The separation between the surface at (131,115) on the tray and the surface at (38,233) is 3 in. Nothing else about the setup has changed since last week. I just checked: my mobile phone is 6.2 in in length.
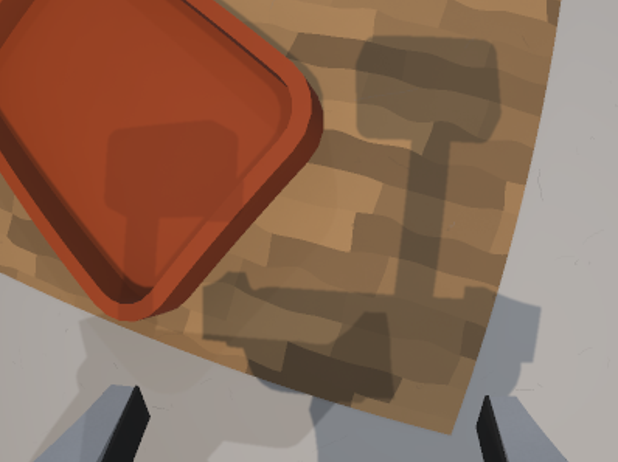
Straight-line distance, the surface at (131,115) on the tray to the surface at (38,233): 3 in.
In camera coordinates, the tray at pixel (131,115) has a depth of 8 in.
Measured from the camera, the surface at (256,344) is 7 in away.
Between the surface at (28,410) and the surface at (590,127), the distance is 12 in.
